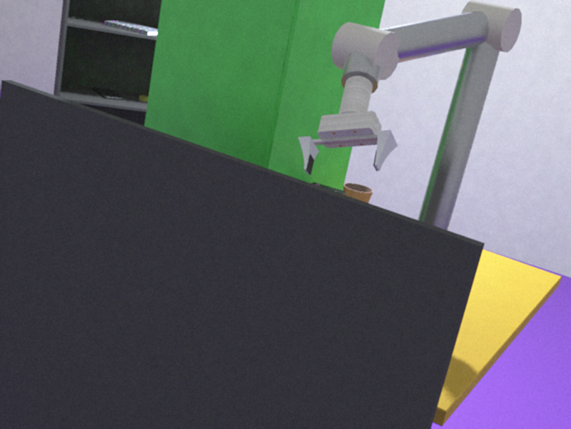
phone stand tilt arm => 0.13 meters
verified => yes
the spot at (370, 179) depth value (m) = 4.88
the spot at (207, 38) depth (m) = 1.51
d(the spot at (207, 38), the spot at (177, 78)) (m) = 0.12
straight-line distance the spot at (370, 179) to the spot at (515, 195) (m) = 0.92
